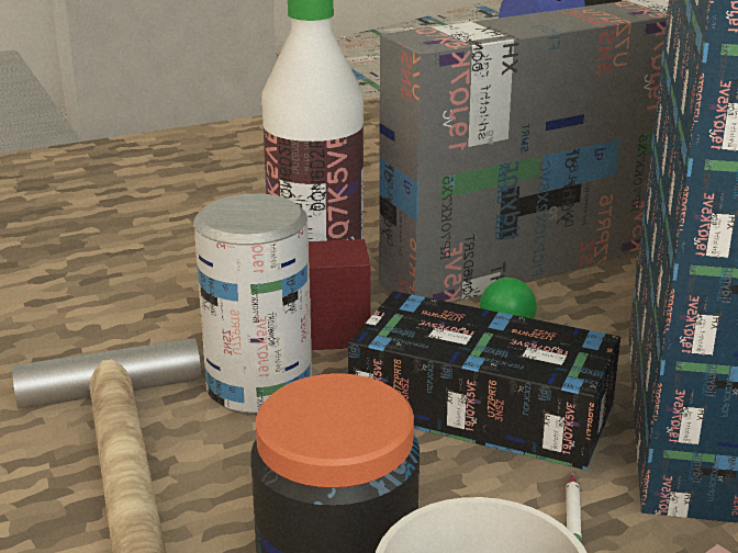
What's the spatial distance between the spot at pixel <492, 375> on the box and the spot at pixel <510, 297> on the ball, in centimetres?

Approximately 12.4 cm

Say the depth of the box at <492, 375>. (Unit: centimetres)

Approximately 62.4 cm

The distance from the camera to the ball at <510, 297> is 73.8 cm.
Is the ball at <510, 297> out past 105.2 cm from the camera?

No

